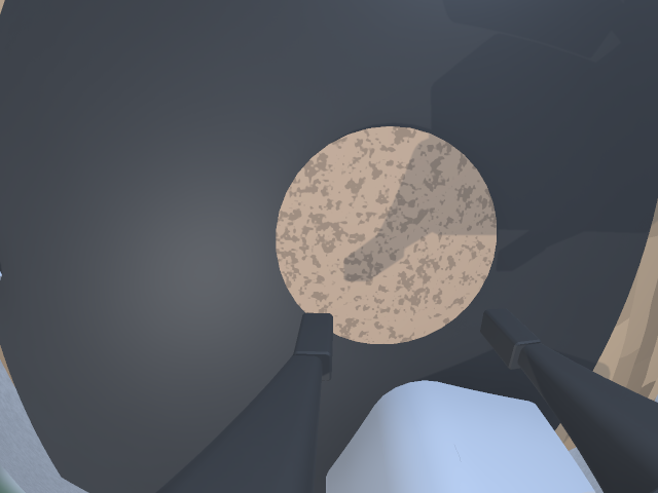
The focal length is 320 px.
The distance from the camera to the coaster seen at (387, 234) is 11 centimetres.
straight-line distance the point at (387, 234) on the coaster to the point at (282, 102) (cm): 6
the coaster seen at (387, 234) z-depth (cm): 11
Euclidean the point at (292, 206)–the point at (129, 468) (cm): 22
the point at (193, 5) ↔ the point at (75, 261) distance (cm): 12
